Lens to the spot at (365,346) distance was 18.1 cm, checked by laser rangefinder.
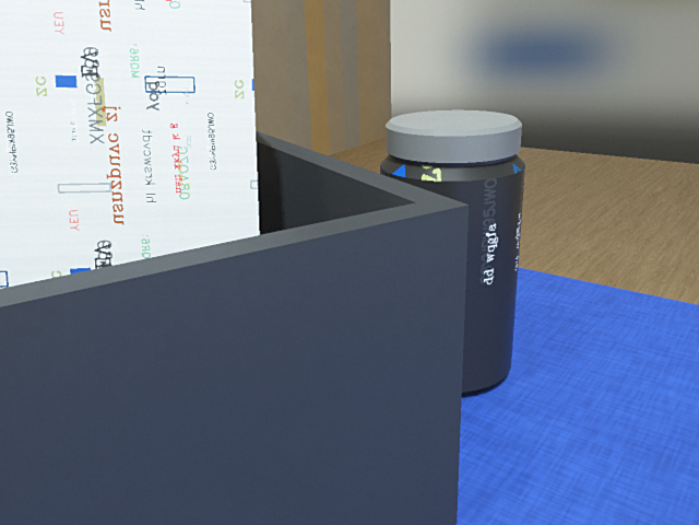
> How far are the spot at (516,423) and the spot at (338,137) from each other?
about 447.1 cm
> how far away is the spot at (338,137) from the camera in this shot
about 463.9 cm
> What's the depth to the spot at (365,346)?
18.1 cm
